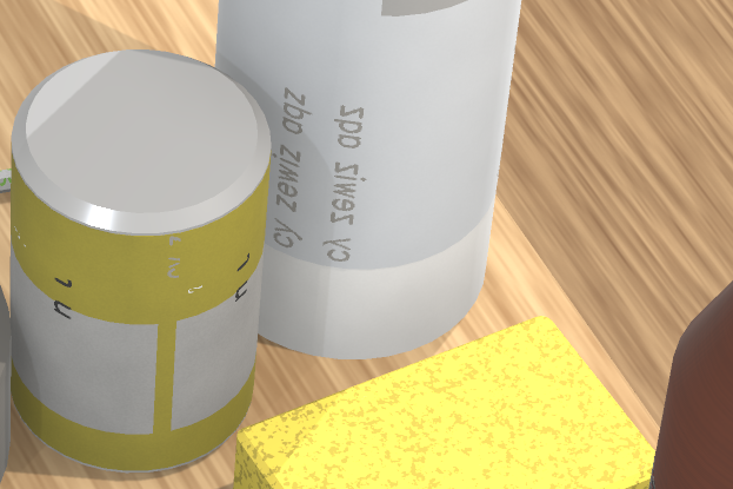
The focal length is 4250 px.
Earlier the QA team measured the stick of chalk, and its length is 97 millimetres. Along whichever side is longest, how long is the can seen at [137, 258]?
126 millimetres

